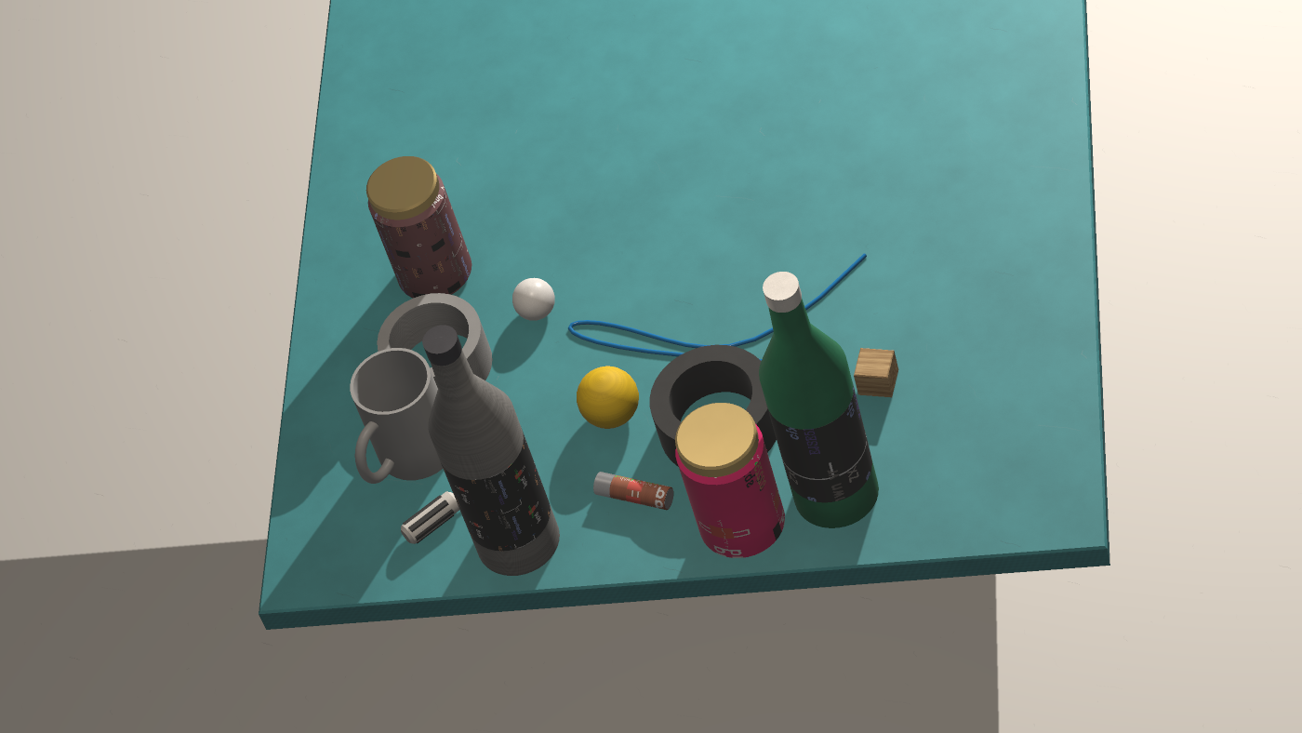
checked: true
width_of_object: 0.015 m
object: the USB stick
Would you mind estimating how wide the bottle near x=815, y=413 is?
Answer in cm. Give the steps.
Distance from the camera ≈ 325.7 cm
Edges: (768, 411), (853, 387)
Apparent size = √((853 − 768)² + (411 − 387)²) = 88 px
Focal length ≈ 3830 px
Real size = distance from the camera × apparent size / focal length = 325.7 × 88 / 3830 = 7.5 cm
